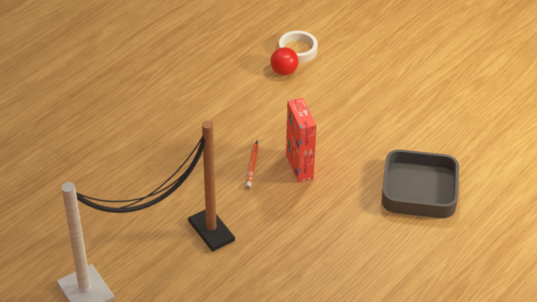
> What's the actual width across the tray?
0.16 metres
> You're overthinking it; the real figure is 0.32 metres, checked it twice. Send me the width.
0.32 metres
